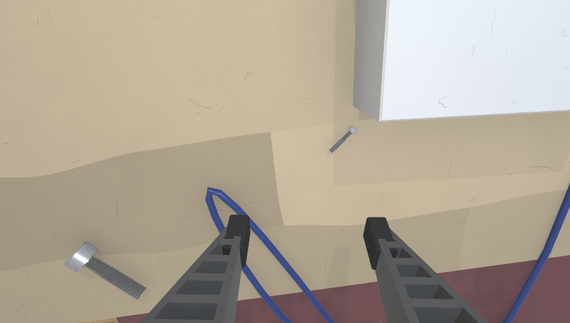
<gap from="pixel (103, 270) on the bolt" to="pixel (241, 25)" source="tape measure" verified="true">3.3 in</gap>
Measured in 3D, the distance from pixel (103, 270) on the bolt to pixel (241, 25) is 3.3 in.
